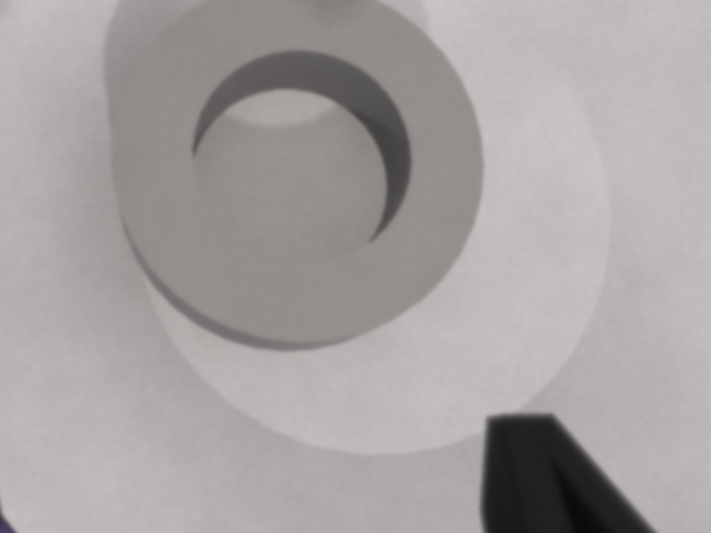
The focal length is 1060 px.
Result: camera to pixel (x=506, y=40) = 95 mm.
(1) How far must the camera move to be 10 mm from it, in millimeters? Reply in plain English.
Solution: It works out to 85 mm.
